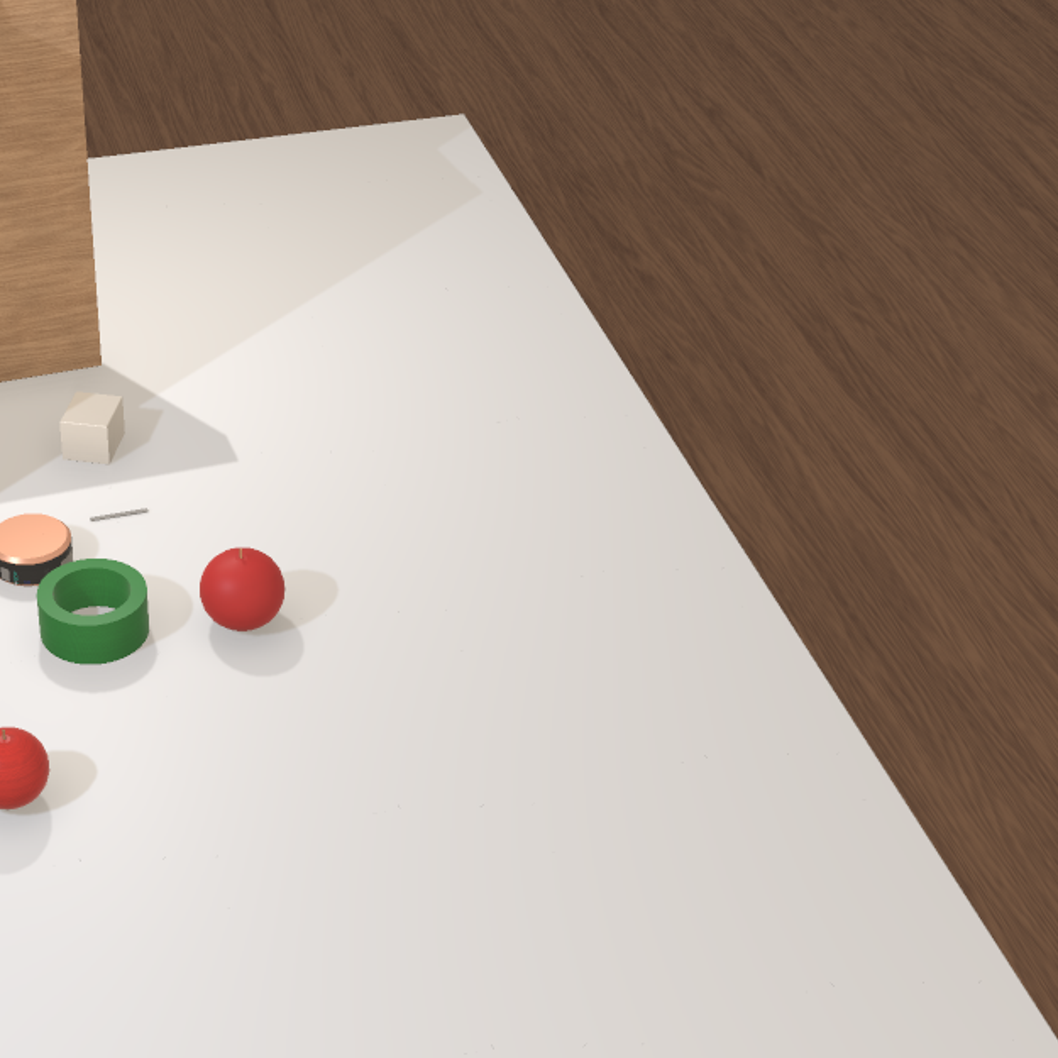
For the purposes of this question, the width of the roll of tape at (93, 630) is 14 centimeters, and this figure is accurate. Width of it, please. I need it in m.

0.14 meters.

